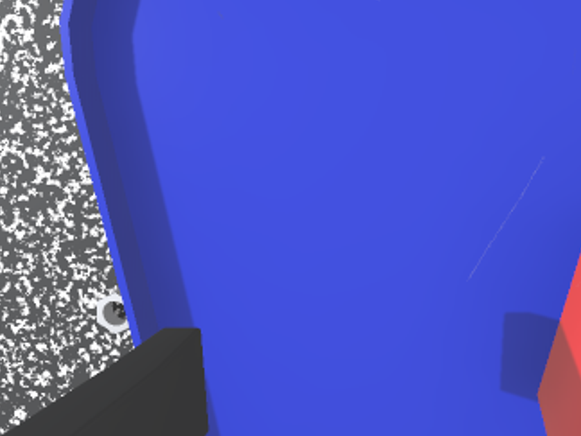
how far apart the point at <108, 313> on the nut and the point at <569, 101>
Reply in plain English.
Taking depth into account, the point at <108, 313> on the nut and the point at <569, 101> are 13 centimeters apart.

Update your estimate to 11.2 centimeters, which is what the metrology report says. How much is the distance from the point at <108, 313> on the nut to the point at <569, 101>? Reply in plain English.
The Euclidean distance from the point at <108, 313> on the nut to the point at <569, 101> measures 11.2 centimeters.

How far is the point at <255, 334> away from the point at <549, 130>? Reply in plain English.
As the crow flies, the point at <255, 334> to the point at <549, 130> is 7.9 centimeters.

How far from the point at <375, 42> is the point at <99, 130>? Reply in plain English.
The 3D distance between the point at <99, 130> and the point at <375, 42> comes to 6 centimeters.

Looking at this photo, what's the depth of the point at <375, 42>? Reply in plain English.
The point at <375, 42> is at a depth of 14.3 centimeters.

